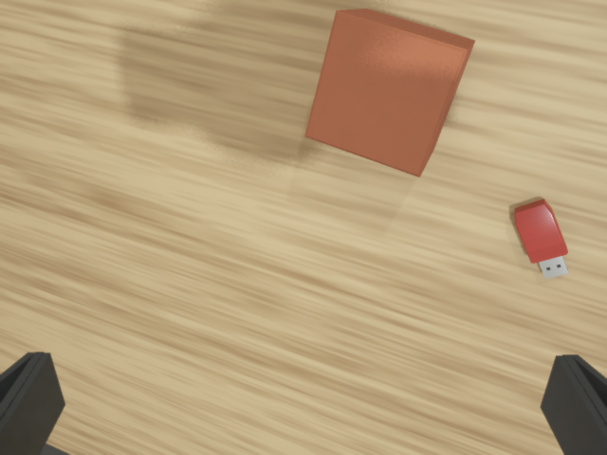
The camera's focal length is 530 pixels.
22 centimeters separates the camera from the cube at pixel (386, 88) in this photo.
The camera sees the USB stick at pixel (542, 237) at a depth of 26.6 centimeters.
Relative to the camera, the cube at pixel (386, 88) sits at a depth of 22 centimeters.
